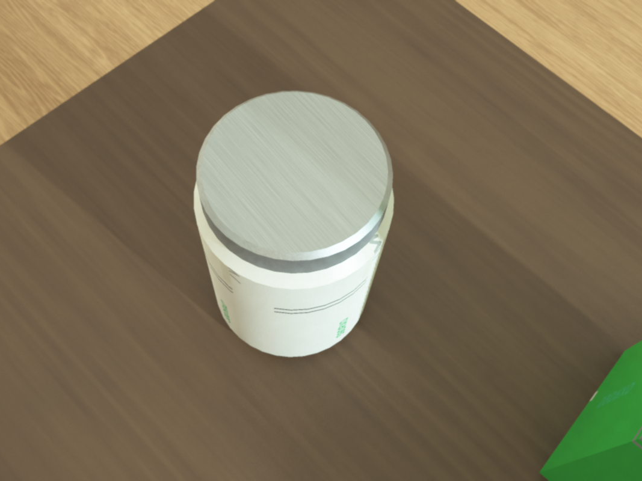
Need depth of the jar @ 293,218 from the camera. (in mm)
Estimated at 225 mm.

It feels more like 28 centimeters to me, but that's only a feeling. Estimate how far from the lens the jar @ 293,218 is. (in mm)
225 mm, roughly.

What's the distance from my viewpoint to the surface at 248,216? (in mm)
It's about 225 mm away.

